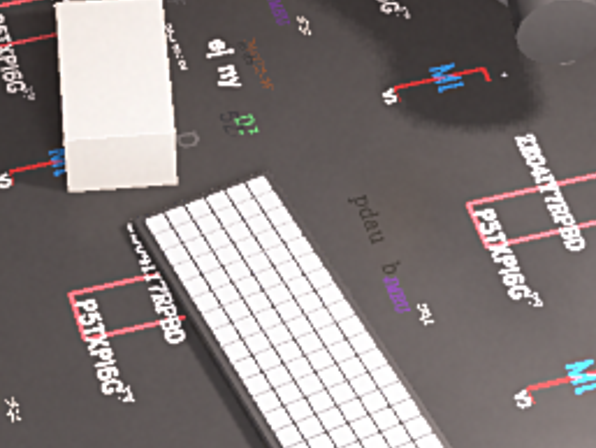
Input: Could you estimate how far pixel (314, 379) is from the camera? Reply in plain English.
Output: About 2.3 meters.
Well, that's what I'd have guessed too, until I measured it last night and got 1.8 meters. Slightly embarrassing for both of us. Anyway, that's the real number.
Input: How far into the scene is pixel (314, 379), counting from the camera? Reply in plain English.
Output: 1.8 meters from the camera.
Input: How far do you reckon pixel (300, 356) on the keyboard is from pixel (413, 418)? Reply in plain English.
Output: Straight line: 0.09 meters.
